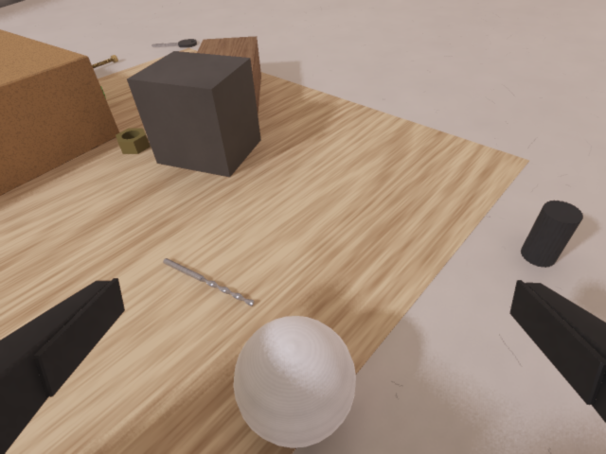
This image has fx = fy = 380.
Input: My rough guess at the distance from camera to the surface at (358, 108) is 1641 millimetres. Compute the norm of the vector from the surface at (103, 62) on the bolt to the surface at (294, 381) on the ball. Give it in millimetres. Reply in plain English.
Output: Close to 419 millimetres.
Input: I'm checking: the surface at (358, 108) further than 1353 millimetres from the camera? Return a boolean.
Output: False
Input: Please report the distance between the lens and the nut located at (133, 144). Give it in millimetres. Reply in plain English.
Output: About 263 millimetres.
